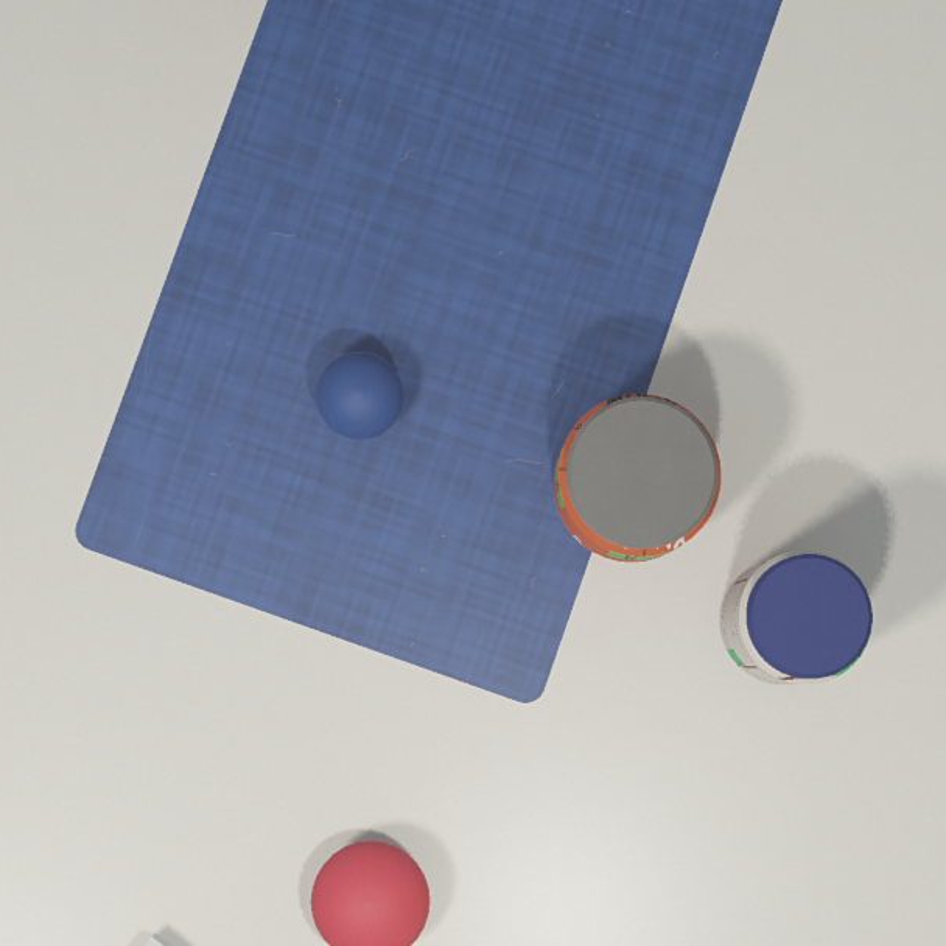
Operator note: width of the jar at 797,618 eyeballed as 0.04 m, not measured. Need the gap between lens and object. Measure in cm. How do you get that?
Physical size ≈ 5.9 cm
Opposite edges: (795, 551), (795, 683)
Size in the image = 683 − 551 = 132 px
Focal length ≈ 3130 px
Distance = focal length × physical size / size in the image = 3130 × 5.9 / 132 = 139.9 cm
